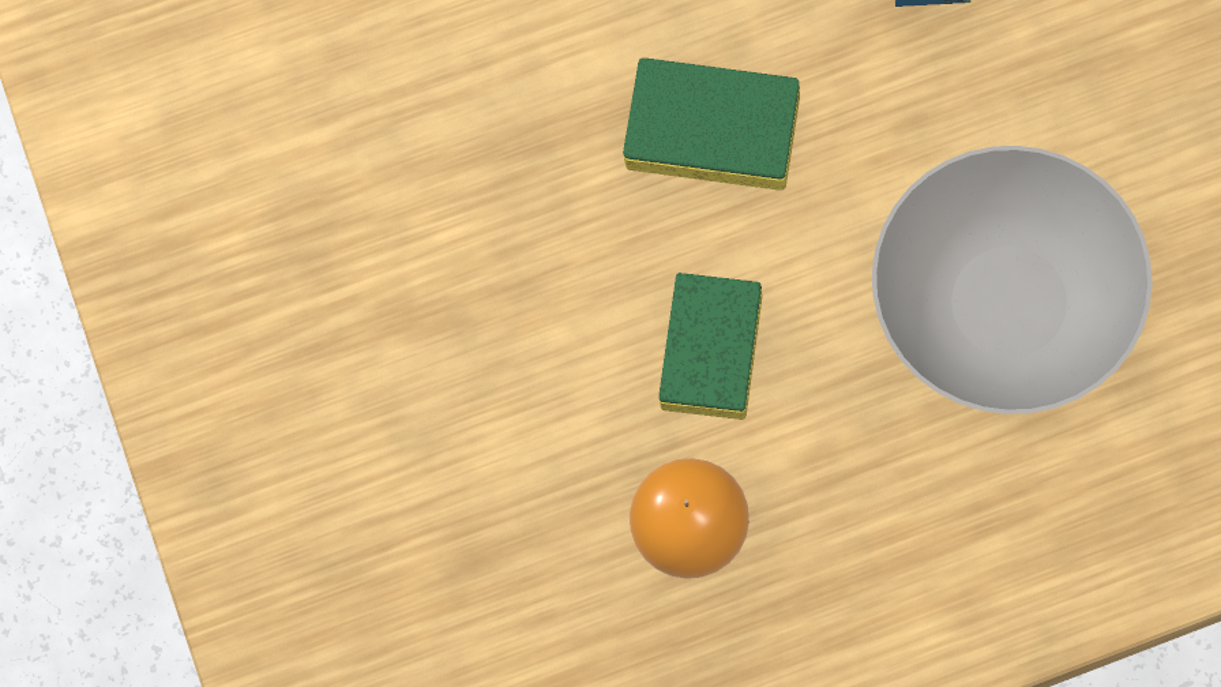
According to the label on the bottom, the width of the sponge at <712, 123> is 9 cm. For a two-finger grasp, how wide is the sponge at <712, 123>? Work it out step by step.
Actual size = 9.0 cm (given)
No estimate is needed, so the answer is 9.0 cm.
